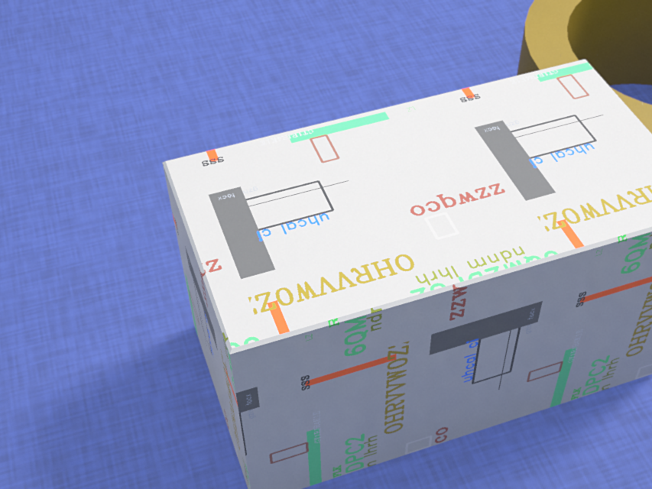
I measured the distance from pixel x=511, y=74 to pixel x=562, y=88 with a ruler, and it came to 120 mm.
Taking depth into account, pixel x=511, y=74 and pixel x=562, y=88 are 120 mm apart.
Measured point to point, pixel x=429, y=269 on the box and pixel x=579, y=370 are 71 mm apart.
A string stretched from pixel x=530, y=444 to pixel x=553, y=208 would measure 74 mm.
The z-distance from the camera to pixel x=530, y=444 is 272 mm.
